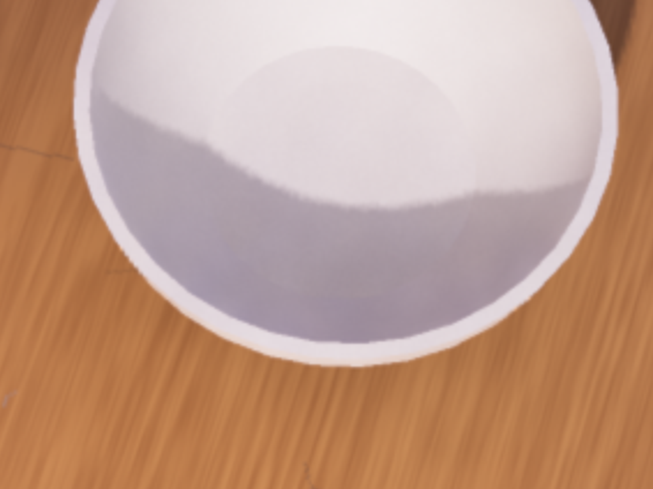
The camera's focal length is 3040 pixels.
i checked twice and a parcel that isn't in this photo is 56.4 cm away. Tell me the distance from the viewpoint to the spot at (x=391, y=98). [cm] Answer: 62.3 cm
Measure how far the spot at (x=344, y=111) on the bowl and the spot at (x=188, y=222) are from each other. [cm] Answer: 4.1 cm
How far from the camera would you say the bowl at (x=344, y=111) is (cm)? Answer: 62.1 cm
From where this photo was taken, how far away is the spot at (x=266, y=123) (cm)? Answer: 62 cm
